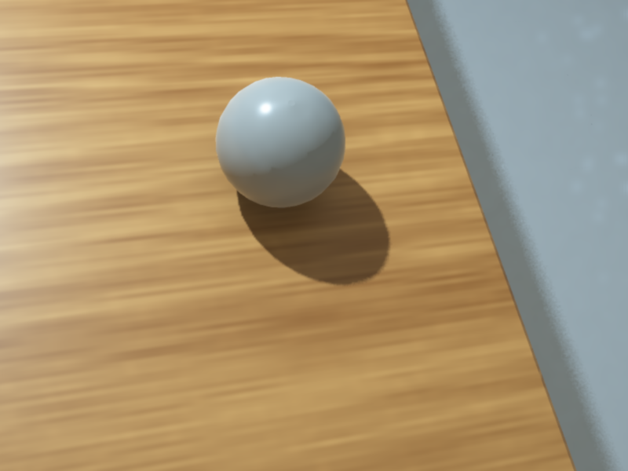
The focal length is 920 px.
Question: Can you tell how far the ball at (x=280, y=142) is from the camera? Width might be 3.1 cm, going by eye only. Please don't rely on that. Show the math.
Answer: Actual span ≈ 4.1 cm
Edge pixels: (234, 96), (326, 187)
Span in the image = √((326 - 234)² + (187 - 96)²) = 129 px
Distance from the camera = focal length · actual span / span in the image = 920 · 4.1 / 129 = 29.2 cm
